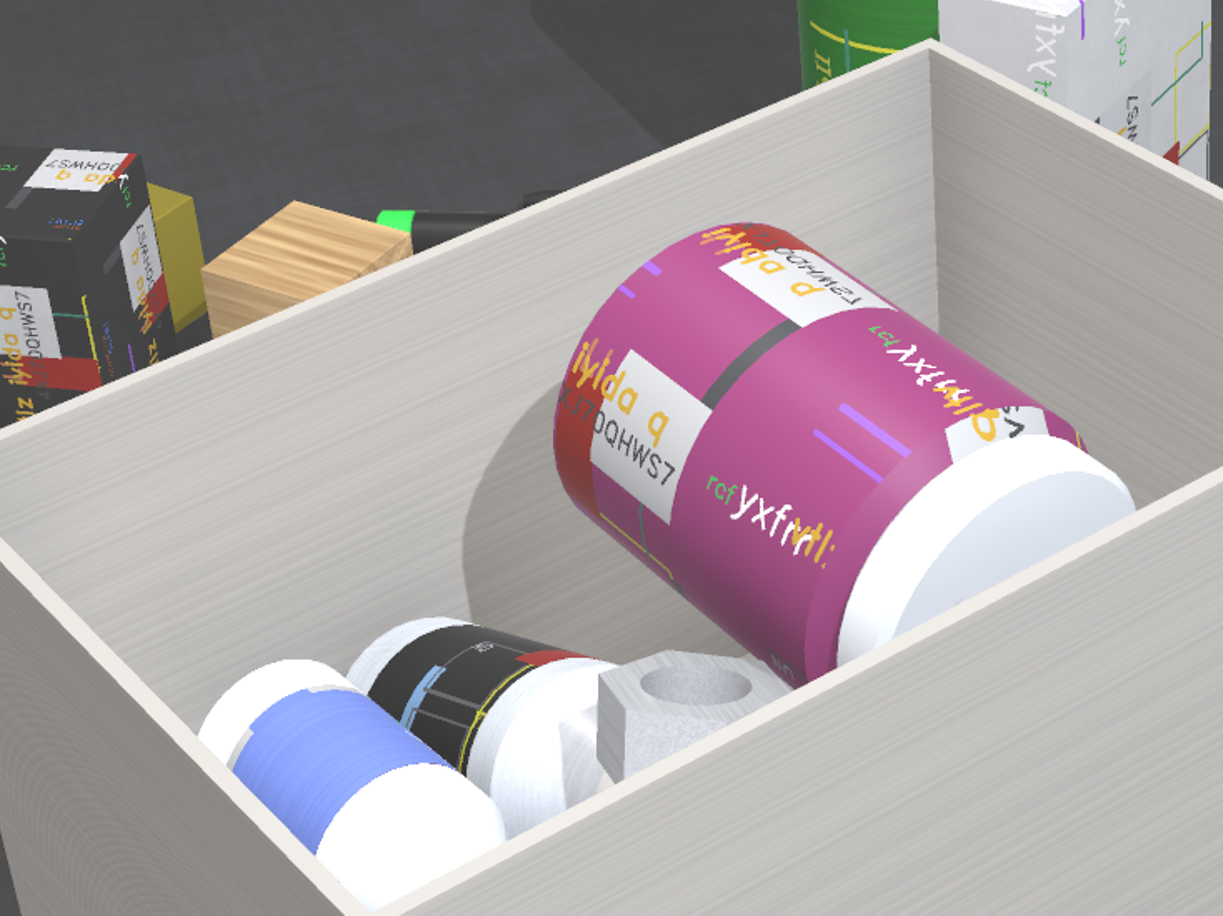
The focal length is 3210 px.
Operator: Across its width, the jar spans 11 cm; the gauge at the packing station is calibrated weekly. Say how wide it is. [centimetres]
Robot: 11 cm.
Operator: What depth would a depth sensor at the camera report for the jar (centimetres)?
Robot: 93.7 cm.
